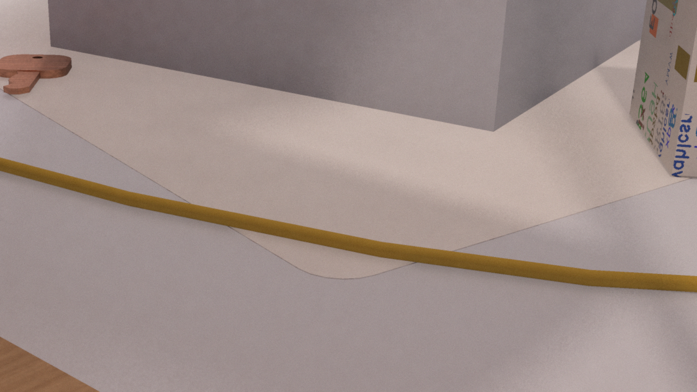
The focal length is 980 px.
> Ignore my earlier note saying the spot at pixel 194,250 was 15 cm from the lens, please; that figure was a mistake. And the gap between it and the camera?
22.7 cm.
